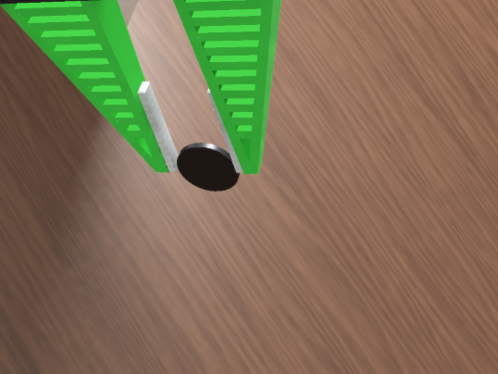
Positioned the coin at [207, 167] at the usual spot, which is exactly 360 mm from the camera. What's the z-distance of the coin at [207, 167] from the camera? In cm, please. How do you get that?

Distance from the camera = 36.0 cm (given)
So the depth is 36.0 cm.
